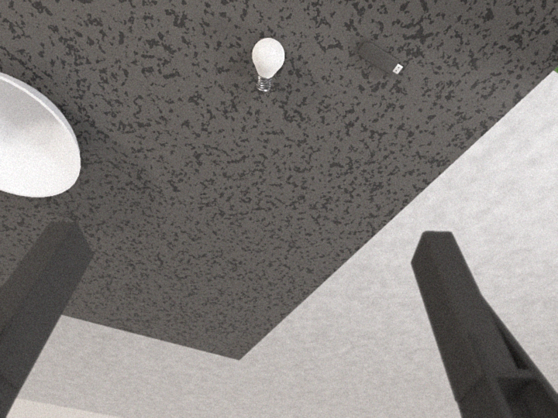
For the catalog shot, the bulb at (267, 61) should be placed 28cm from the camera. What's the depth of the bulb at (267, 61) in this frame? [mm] 315 mm.
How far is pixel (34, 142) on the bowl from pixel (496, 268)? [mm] 2107 mm.
